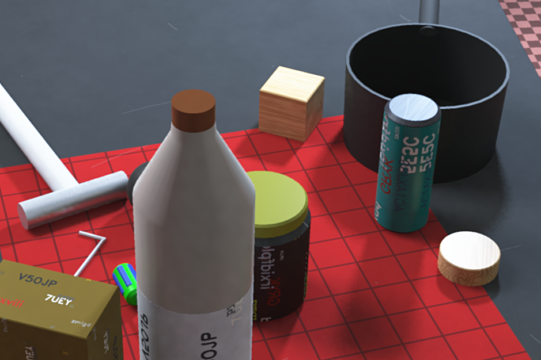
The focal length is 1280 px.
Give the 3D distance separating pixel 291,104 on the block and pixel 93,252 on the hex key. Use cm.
~27.9 centimeters.
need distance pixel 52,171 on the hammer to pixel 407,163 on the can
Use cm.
~35.6 centimeters.
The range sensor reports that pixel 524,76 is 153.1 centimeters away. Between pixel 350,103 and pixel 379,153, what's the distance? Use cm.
~6.3 centimeters.
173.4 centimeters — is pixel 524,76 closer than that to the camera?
Yes.
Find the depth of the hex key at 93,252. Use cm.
~124.1 centimeters.
